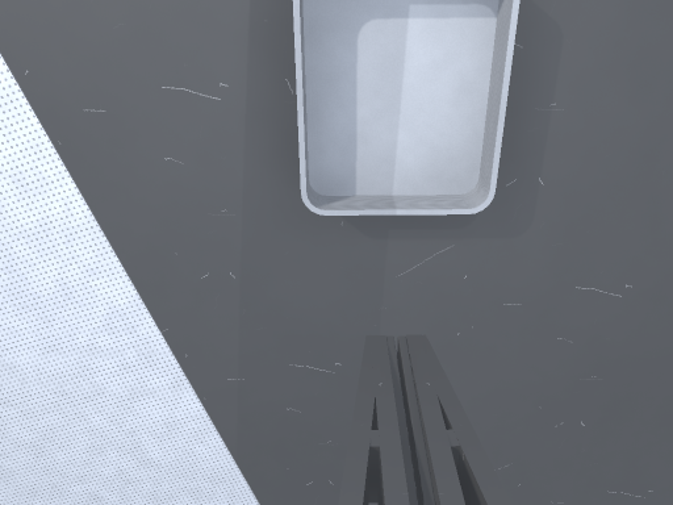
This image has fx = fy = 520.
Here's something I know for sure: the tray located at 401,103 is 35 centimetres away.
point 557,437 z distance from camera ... 48 centimetres
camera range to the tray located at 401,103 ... 35 centimetres
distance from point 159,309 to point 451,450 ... 38 centimetres
